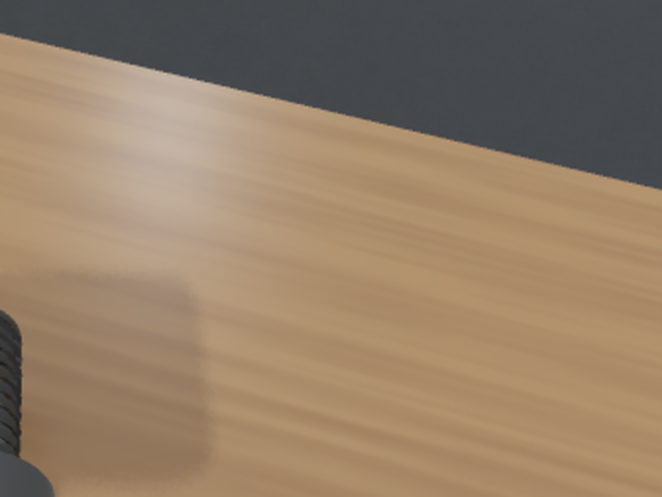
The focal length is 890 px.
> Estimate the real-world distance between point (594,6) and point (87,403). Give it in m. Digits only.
2.166
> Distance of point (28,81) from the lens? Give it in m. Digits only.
0.254
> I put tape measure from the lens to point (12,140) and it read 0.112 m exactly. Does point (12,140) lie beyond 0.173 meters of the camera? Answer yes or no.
no
